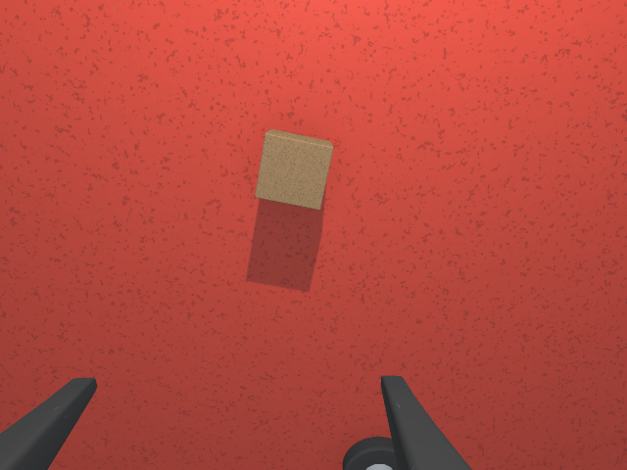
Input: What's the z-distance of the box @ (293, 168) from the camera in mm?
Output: 377
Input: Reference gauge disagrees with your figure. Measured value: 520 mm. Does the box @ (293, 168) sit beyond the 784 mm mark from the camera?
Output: no
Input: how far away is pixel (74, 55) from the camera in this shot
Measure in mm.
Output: 560
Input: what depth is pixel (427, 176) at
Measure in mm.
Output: 615
